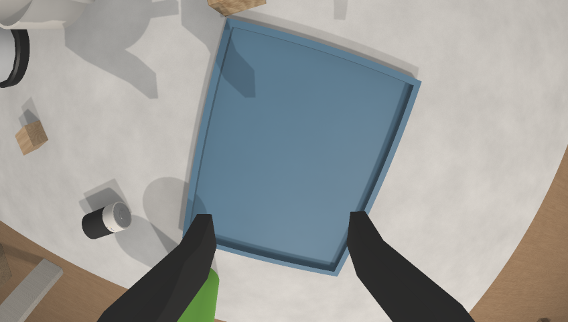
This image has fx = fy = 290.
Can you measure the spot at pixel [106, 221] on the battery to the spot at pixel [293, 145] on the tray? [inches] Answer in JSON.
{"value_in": 8.8}
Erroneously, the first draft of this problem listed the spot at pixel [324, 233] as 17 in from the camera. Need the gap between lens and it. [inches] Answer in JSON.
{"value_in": 12}
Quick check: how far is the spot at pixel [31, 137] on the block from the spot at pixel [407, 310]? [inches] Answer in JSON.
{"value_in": 15.5}
